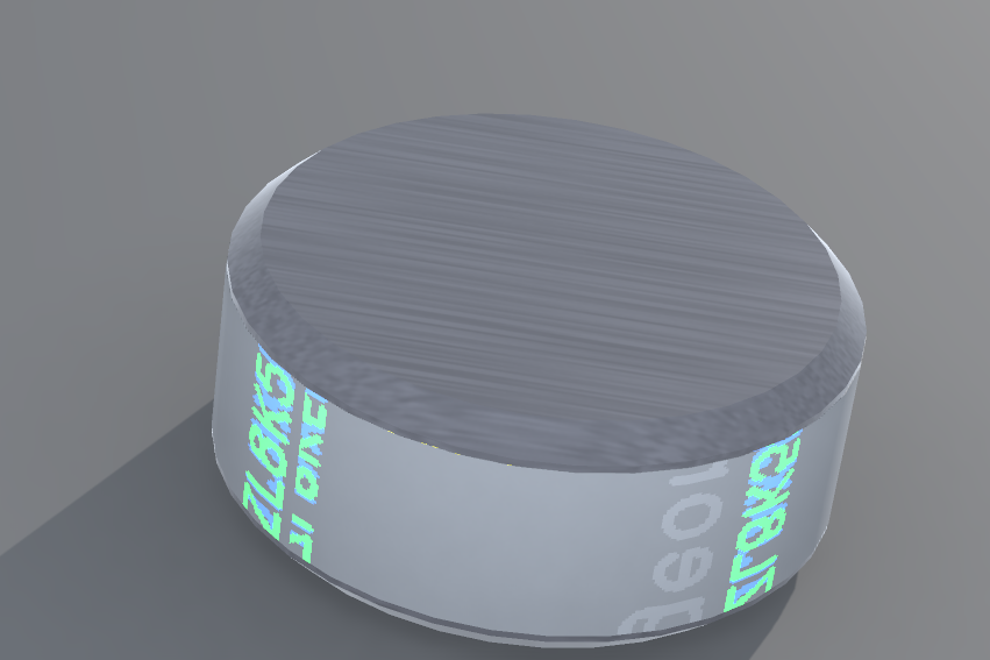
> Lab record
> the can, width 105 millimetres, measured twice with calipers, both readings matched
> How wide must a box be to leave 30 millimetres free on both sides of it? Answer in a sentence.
Going by the figure you gave, it's 165 millimetres.
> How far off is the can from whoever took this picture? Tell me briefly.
Depth: 541 millimetres.
